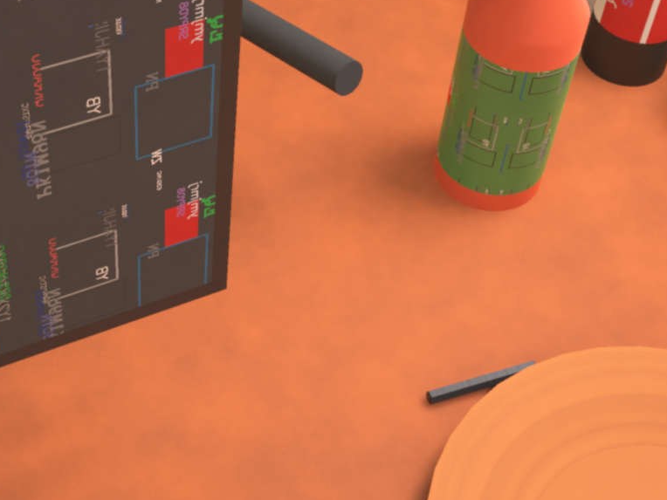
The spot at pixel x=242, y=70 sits 95.6 cm from the camera.
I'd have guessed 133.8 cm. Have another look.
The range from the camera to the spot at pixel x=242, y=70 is 95.6 cm.
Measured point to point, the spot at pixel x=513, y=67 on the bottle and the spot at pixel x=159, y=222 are 25.6 cm apart.
